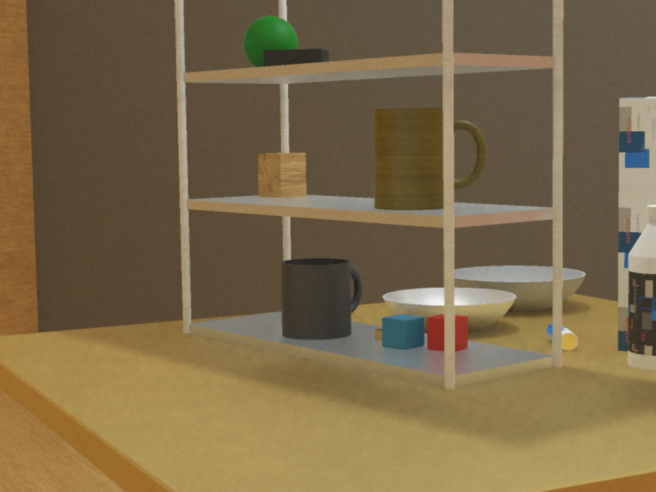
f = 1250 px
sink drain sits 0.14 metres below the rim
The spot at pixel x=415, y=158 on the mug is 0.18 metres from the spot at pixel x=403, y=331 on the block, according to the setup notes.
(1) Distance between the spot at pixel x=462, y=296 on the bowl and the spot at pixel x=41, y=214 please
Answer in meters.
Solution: 3.97 metres.
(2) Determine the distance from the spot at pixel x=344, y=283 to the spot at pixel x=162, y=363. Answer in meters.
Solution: 0.21 metres.
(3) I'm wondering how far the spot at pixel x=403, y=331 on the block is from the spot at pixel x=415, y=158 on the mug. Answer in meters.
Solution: 0.18 metres.
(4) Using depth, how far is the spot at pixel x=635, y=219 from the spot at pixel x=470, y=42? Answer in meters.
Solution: 3.09 metres.
